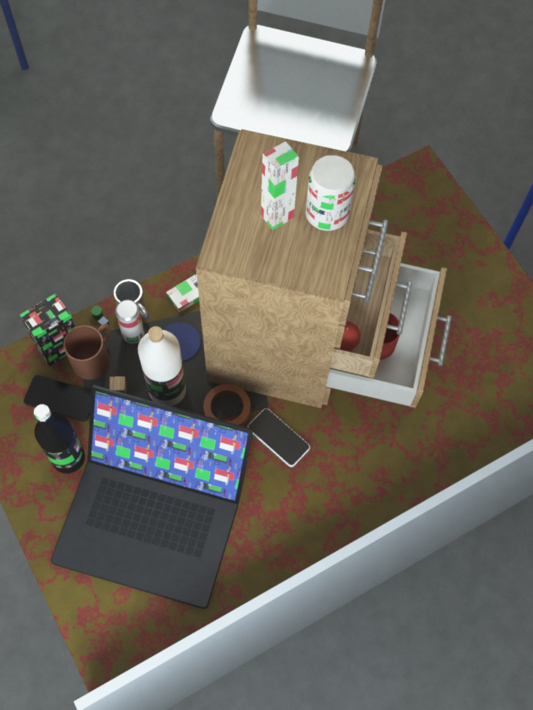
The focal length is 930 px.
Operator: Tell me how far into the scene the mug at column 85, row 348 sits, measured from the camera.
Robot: 2.22 m
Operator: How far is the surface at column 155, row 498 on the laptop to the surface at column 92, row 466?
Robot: 0.16 m
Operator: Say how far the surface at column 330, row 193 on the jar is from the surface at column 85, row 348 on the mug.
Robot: 0.85 m
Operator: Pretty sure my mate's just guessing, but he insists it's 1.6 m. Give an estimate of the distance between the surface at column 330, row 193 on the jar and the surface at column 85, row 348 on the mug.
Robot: 0.85 m
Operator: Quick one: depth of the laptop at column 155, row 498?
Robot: 2.07 m
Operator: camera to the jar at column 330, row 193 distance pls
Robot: 1.62 m
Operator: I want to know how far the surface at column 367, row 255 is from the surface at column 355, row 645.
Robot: 1.2 m
